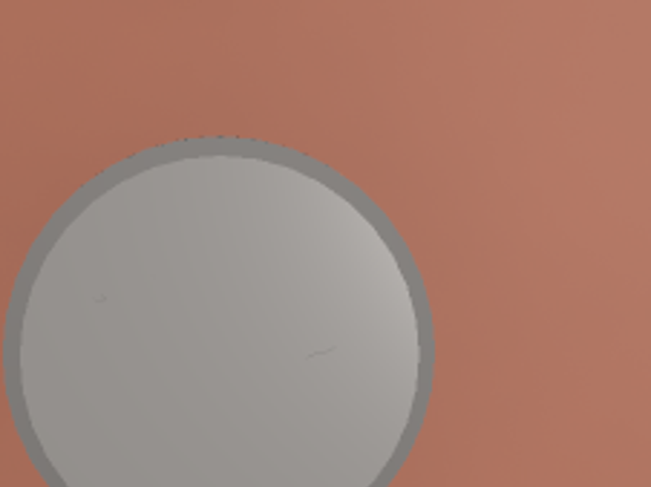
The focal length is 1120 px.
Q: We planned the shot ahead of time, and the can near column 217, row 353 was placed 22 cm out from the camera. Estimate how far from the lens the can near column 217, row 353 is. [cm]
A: Along the camera's viewing axis, the can near column 217, row 353 is 22 centimetres out.
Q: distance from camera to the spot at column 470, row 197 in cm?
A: In camera coordinates, the spot at column 470, row 197 has a depth of 26.1 centimetres.
